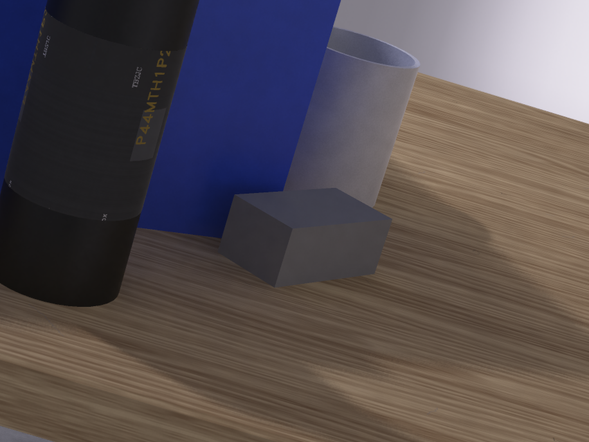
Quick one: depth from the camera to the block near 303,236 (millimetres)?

750 millimetres

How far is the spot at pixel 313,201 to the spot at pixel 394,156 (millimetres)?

257 millimetres

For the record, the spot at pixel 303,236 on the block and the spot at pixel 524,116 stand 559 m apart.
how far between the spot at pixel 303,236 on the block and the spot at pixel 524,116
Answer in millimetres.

559 m can't be right. It looks like about 559 millimetres.

